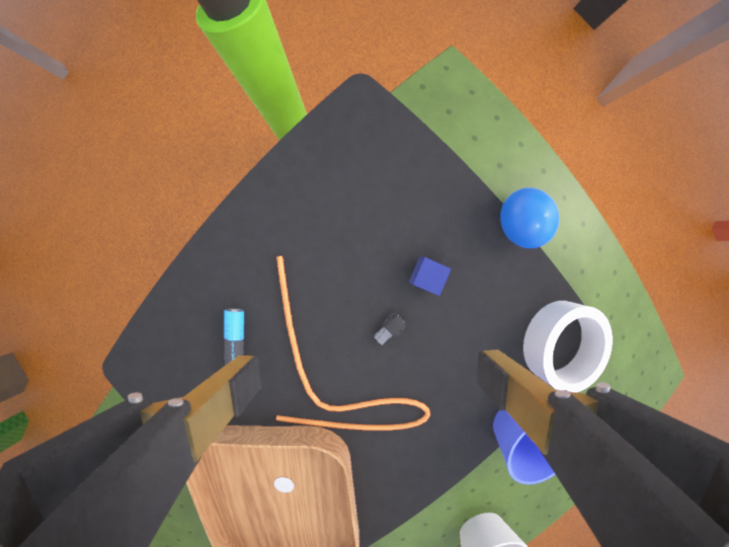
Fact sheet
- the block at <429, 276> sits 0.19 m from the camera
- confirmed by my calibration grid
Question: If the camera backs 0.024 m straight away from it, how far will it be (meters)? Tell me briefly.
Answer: It works out to 0.214 m.

